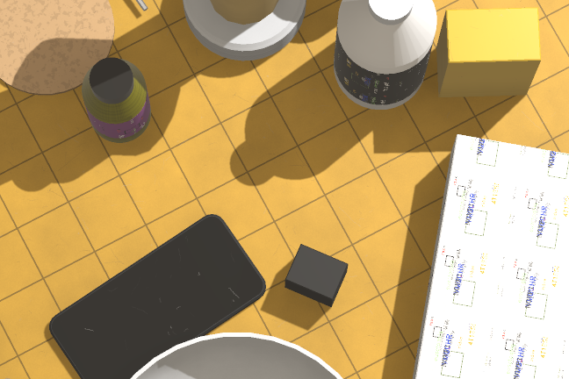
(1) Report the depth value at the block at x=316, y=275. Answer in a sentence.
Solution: Measured from the camera, the block at x=316, y=275 is 1.69 m away.
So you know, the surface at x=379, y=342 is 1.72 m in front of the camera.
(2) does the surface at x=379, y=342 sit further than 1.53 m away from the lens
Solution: yep
